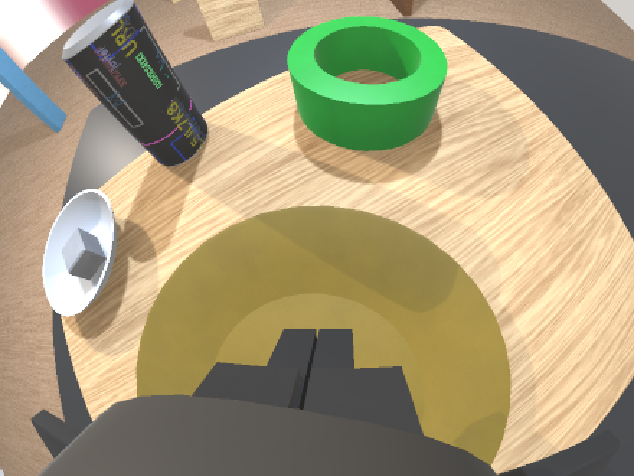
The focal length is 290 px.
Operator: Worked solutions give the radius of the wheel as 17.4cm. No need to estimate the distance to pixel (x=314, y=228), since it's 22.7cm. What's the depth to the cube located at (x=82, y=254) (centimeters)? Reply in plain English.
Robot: The camera is 23.2cm from the cube located at (x=82, y=254).
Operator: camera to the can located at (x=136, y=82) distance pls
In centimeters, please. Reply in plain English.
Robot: 18cm.
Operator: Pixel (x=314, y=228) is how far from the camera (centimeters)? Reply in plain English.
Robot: From what you told me, 22.7cm.
